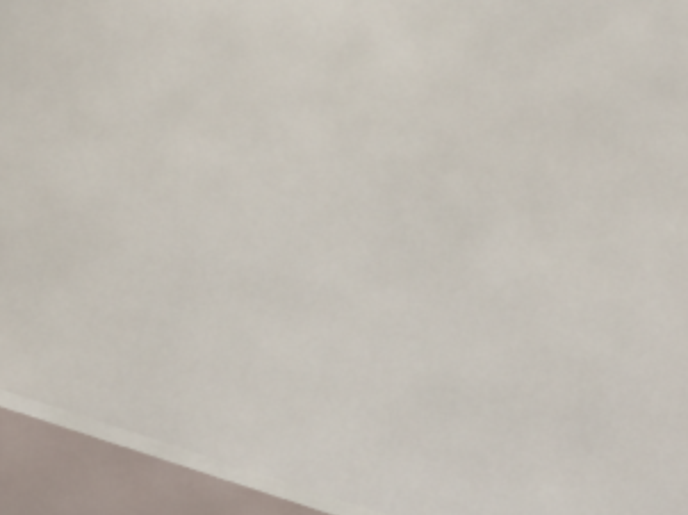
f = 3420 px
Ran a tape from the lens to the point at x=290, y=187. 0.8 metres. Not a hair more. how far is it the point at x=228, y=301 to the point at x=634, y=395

approx. 0.094 metres

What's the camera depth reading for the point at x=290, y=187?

0.8 metres

